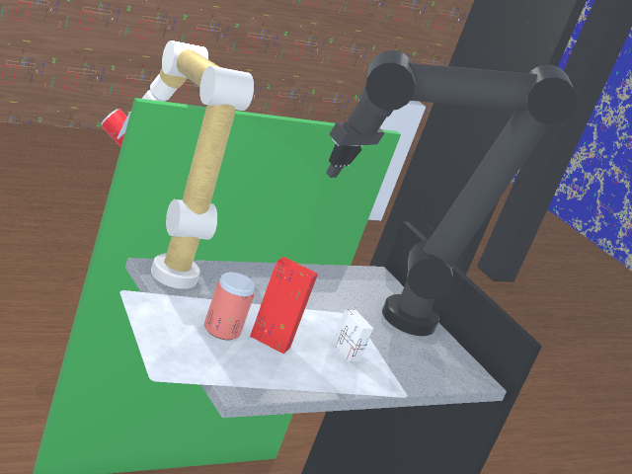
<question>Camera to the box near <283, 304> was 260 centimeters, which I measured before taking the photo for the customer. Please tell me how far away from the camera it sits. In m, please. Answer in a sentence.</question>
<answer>Relative to the camera, the box near <283, 304> sits at a depth of 2.6m.</answer>
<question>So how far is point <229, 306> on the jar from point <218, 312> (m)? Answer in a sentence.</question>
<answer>The straight-line distance between point <229, 306> on the jar and point <218, 312> is 0.03m.</answer>
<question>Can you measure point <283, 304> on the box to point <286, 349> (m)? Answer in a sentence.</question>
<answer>The direct distance between point <283, 304> on the box and point <286, 349> works out to 0.12m.</answer>
